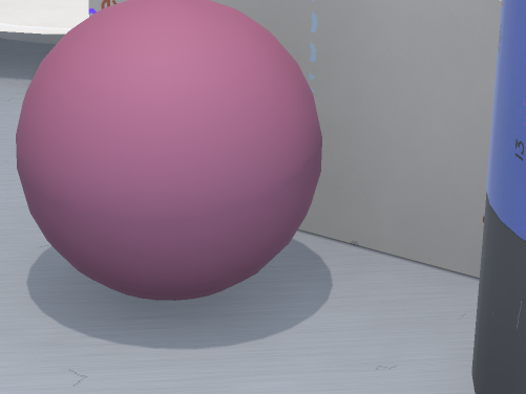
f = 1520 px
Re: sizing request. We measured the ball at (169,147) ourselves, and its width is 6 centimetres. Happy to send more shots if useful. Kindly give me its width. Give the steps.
True size = 6.0 cm (your figure)
Answer: 6.0 cm
